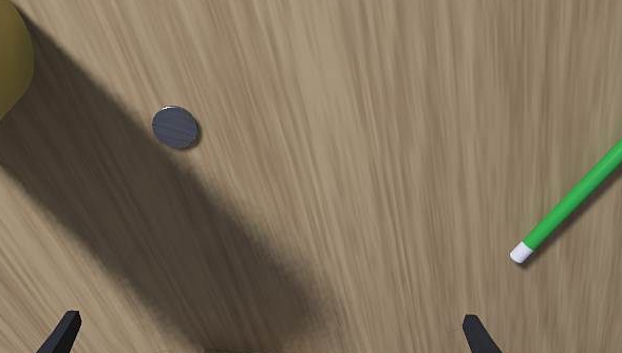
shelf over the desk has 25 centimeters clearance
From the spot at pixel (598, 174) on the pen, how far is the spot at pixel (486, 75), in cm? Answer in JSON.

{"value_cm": 7.7}

